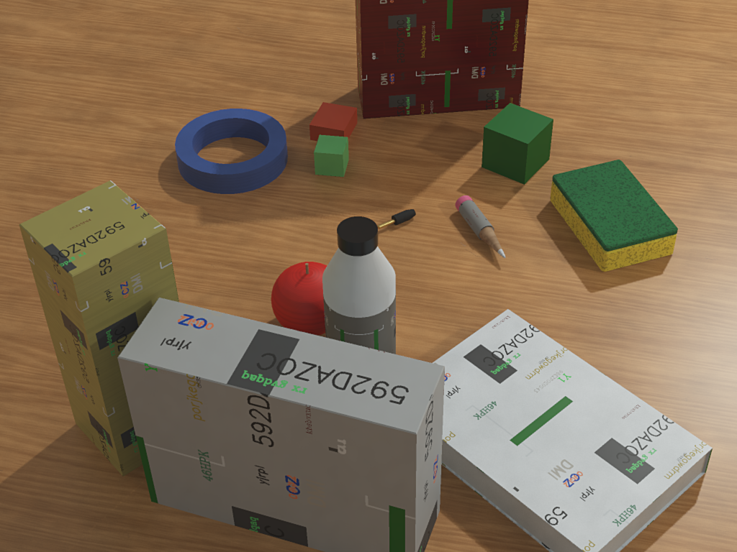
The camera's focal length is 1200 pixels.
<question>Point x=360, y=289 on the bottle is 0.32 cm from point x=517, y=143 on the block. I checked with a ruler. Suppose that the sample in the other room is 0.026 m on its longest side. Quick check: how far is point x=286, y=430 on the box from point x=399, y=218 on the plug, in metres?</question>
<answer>Roughly 0.38 m in a straight line.</answer>
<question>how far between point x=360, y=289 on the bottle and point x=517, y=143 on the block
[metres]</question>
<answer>That 0.32 cm doesn't fit this picture. I'd estimate 0.321 m.</answer>
